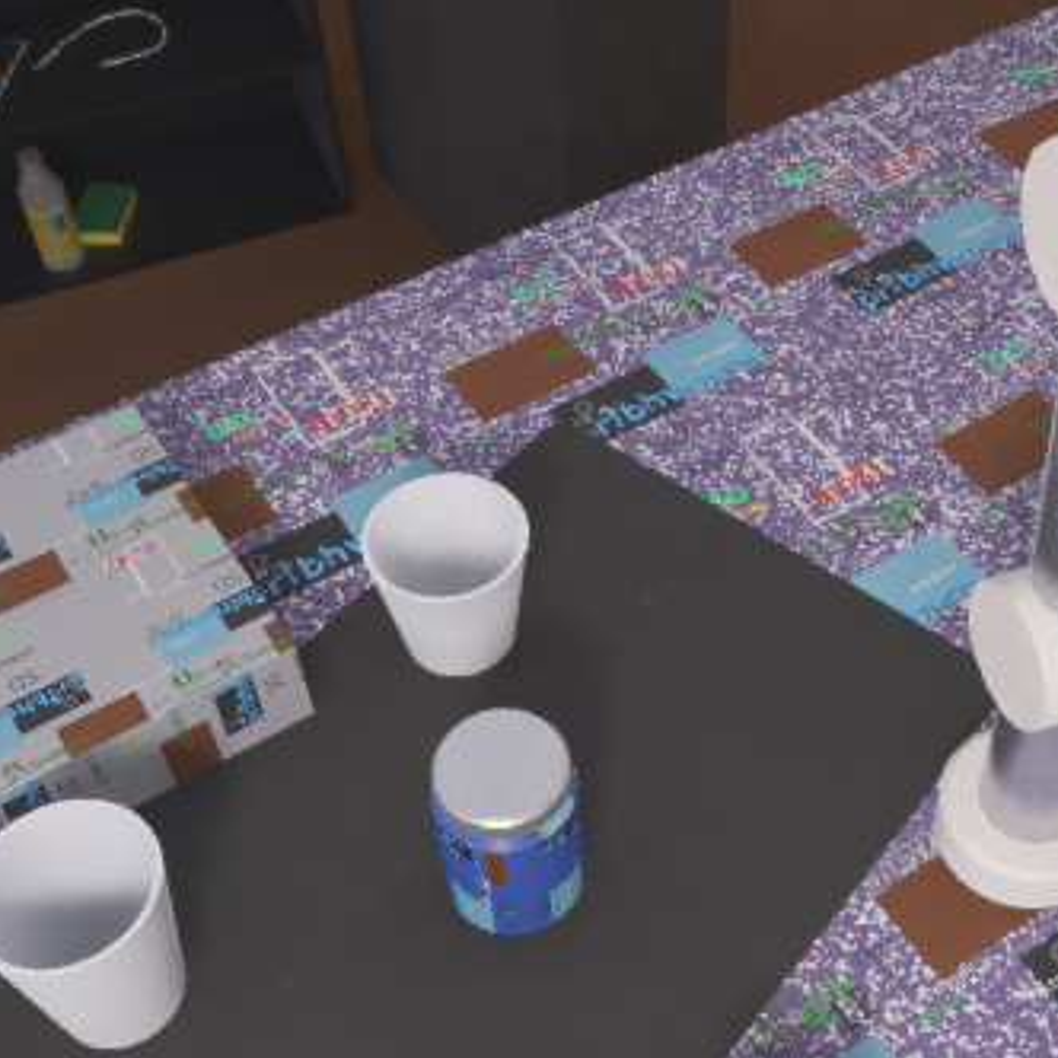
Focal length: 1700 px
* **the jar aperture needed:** 66 mm.
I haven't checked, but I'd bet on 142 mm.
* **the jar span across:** 66 mm.
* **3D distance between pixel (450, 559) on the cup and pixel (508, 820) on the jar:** 238 mm.
